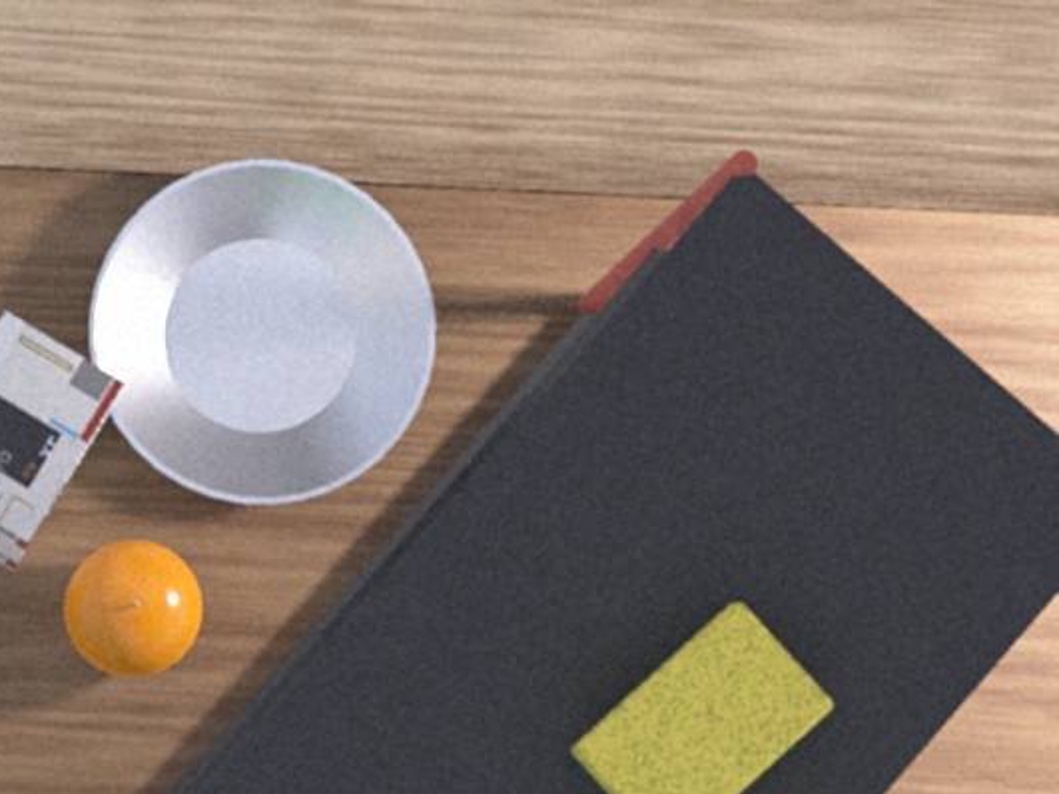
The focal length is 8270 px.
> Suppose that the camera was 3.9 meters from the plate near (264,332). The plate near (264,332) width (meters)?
0.16 meters
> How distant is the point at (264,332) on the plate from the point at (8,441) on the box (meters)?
0.22 meters
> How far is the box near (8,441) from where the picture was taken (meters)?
3.73 meters
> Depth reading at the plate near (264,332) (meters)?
3.9 meters
